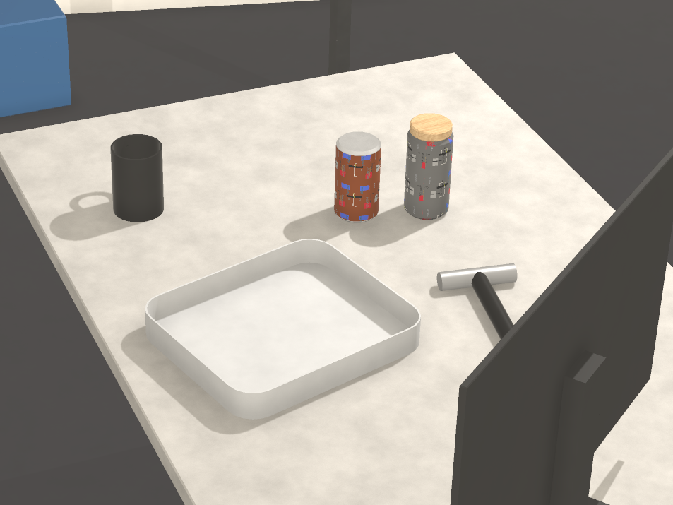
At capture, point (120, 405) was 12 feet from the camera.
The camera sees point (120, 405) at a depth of 12 feet.
